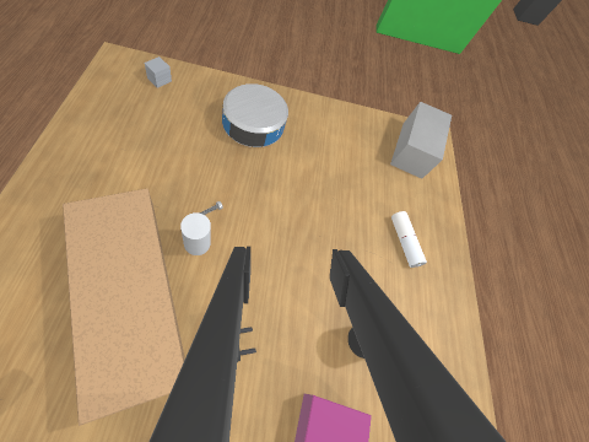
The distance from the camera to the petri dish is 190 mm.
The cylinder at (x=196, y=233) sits 285 mm from the camera.
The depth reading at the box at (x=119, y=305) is 244 mm.
